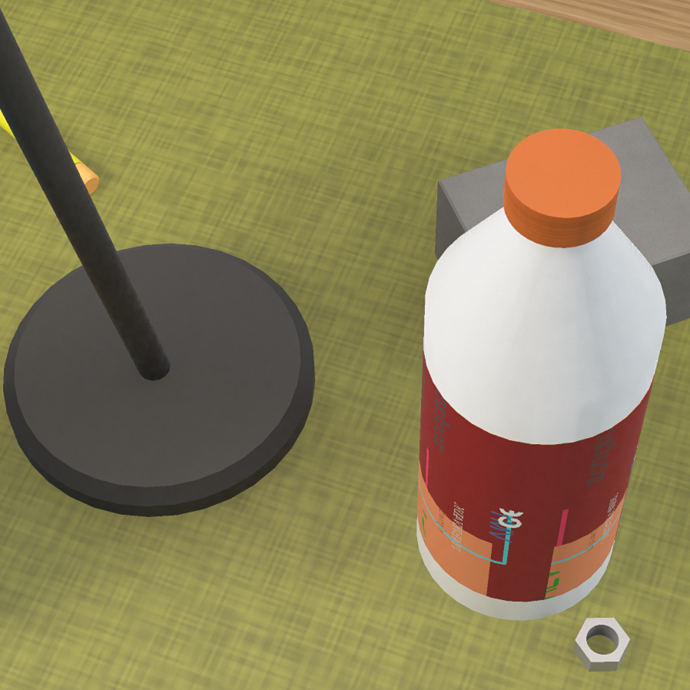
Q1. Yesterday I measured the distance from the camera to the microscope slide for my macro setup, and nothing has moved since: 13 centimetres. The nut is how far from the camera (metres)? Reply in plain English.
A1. The nut sits about 0.604 m away.

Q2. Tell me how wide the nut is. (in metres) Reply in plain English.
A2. About 0.016 m across.

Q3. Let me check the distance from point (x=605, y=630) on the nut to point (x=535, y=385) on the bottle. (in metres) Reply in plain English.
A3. Around 0.146 m.

